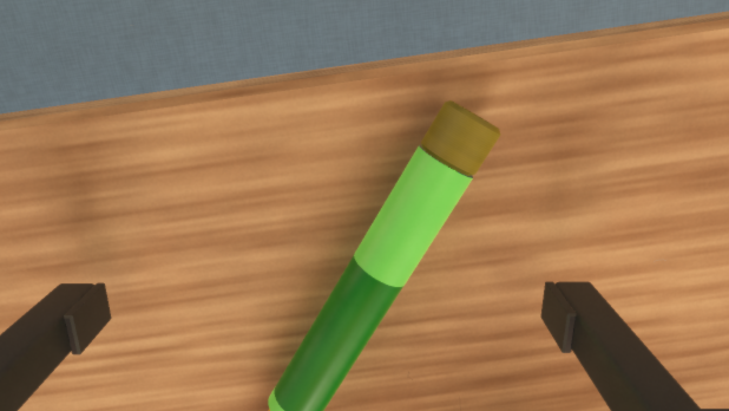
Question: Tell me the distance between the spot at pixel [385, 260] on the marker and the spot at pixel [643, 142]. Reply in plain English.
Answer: About 7.2 centimeters apart.

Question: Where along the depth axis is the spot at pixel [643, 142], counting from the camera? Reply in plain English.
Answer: The spot at pixel [643, 142] sits about 13.1 centimeters away.

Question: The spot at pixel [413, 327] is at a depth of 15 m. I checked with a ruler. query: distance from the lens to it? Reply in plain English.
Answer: Roughly 14.6 centimeters. The 15 m figure must have the wrong number or unit.

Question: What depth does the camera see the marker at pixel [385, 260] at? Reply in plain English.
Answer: I'd say 12.3 centimeters.

